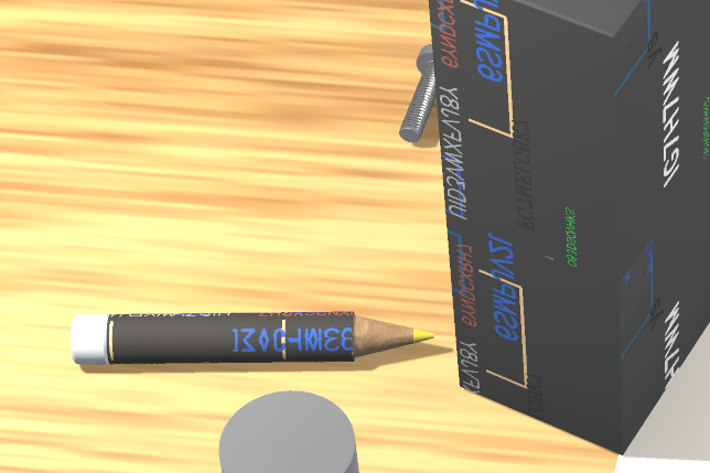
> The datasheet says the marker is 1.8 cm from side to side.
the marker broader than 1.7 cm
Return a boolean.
true
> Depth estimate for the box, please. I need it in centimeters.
approximately 109.5 cm
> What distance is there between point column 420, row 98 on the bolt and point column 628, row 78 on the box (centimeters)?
approximately 25.6 cm
